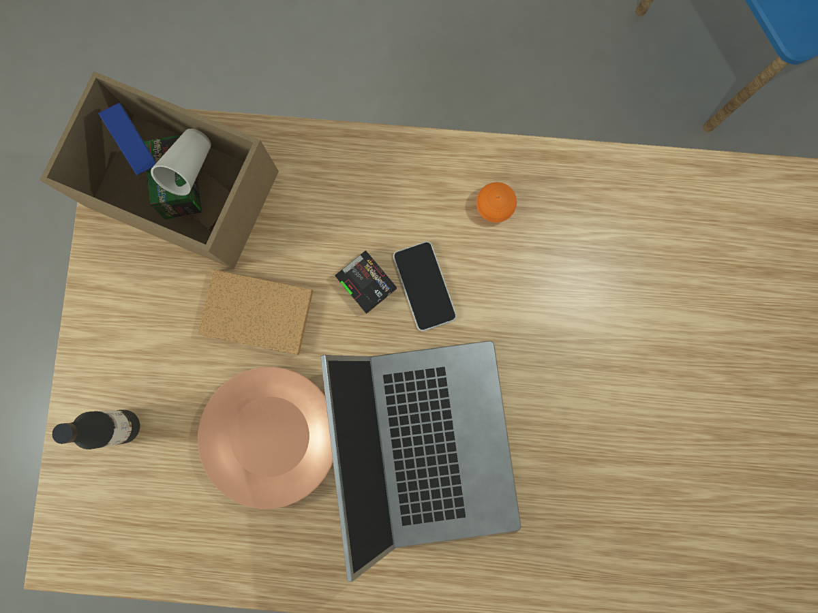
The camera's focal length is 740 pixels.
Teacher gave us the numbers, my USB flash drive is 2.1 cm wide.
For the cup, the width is 6 cm.
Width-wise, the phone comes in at 7.3 cm.
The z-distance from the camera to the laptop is 129.2 cm.
